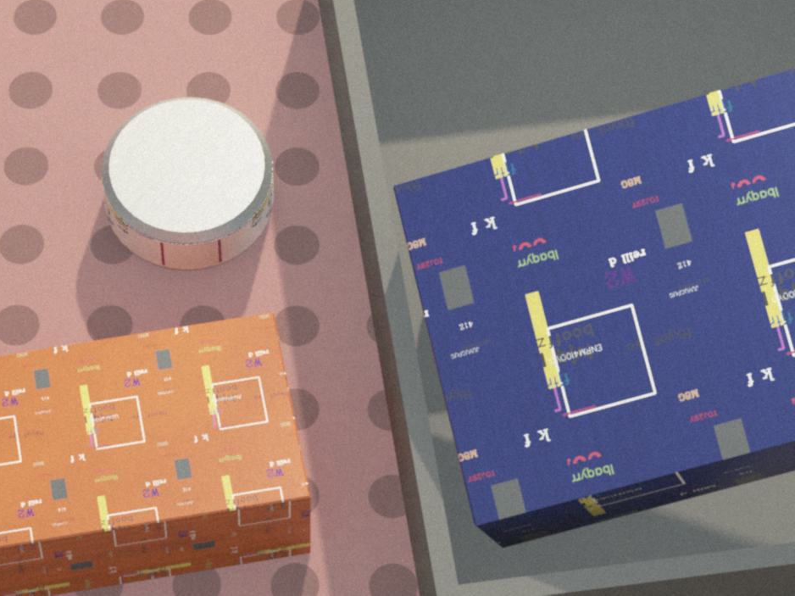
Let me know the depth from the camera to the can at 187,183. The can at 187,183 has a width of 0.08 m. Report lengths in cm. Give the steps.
Actual size = 8.0 cm (as stated)
Edges: (102, 183), (272, 183)
Size in pixels = 272 - 102 = 170 px
Focal length ~ 2900 px
Depth = focal length * actual size / size in pixels = 2900 * 8.0 / 170 = 136.5 cm
